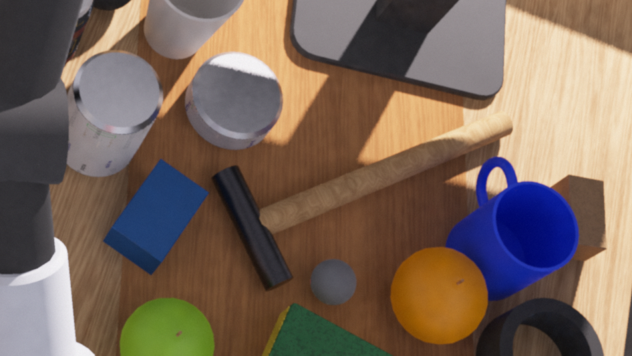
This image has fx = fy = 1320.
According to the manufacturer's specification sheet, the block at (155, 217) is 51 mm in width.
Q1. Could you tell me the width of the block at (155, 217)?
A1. In reality, the block at (155, 217) is 51 mm wide.

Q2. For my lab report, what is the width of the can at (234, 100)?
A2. The width of the can at (234, 100) is 84 mm.

